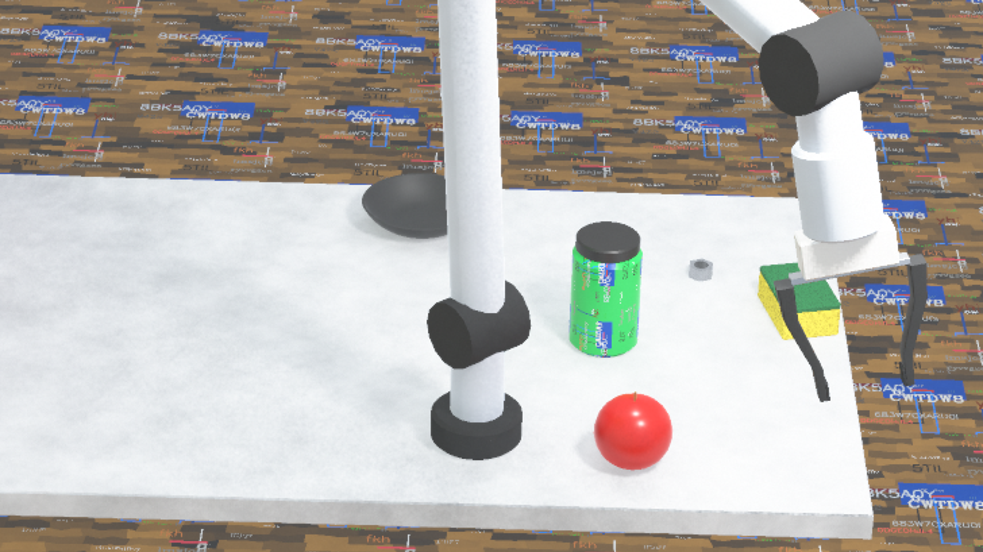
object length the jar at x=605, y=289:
14 cm
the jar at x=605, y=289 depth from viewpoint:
327 cm
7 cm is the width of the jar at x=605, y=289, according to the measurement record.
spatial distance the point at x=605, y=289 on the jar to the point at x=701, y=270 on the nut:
21 cm
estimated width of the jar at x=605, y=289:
7 cm
